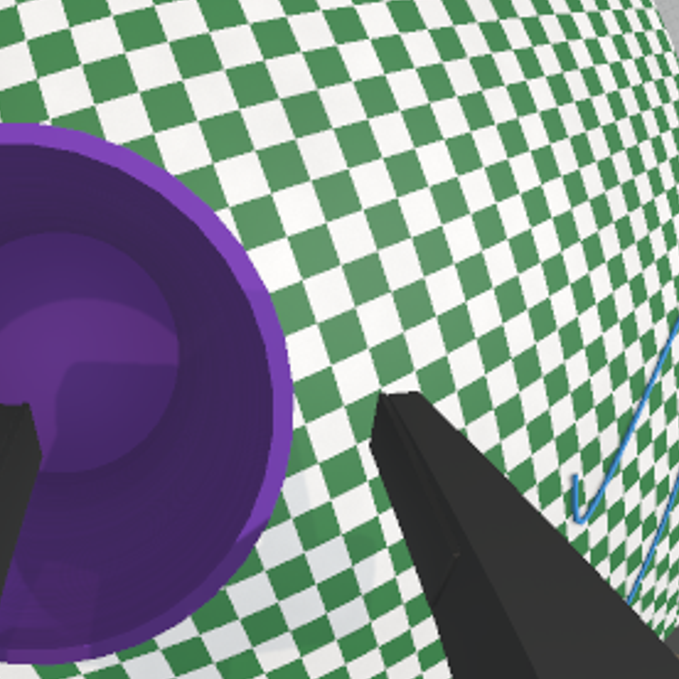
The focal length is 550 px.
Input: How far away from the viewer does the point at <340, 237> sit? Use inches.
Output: 7.2
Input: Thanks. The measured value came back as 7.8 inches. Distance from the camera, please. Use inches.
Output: 7.8
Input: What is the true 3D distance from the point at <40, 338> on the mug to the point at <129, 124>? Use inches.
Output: 3.1
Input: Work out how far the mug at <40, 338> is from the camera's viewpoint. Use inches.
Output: 6
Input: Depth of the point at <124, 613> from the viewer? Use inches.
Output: 3.1
